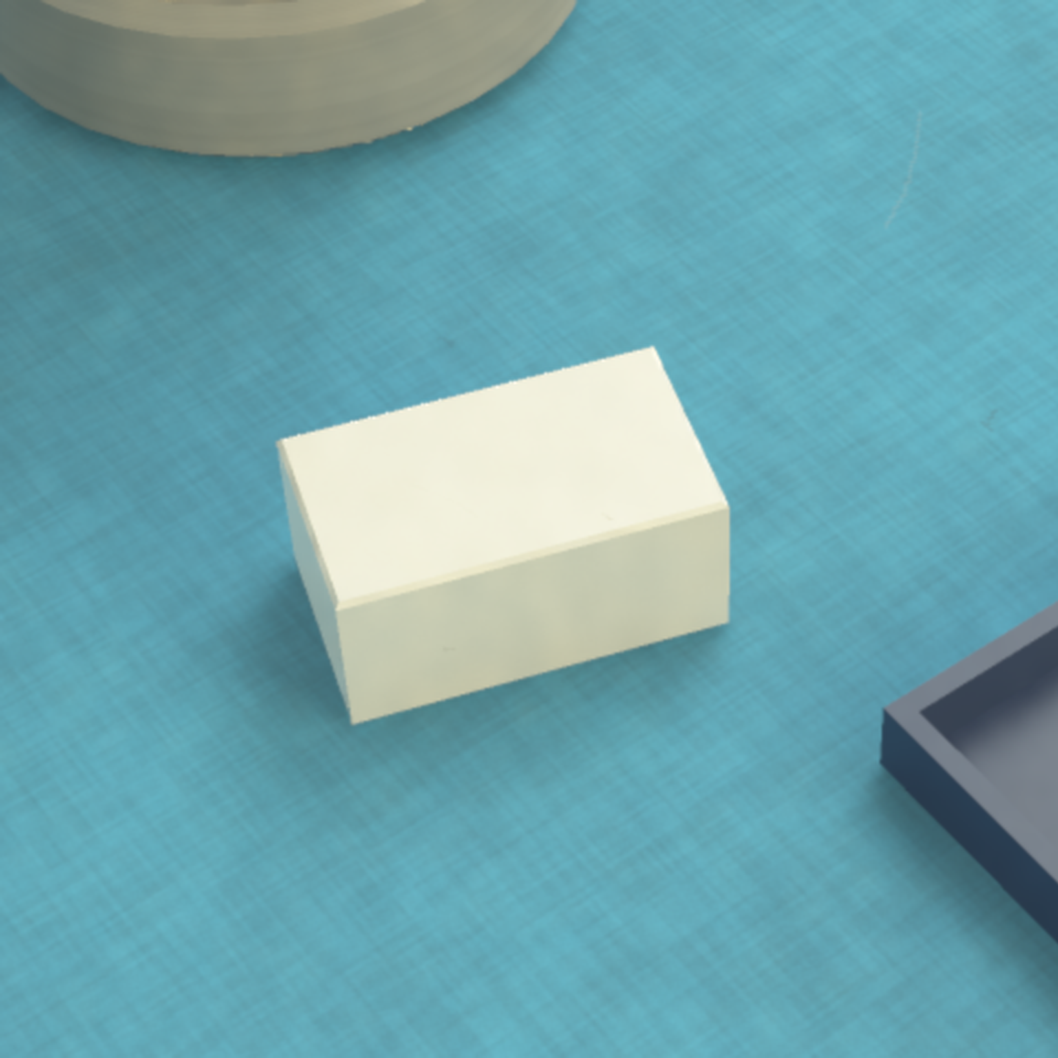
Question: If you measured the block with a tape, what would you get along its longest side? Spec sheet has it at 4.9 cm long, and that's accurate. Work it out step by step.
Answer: Physical size ≈ 4.9 cm (from the question)
So the length is 4.9 cm.
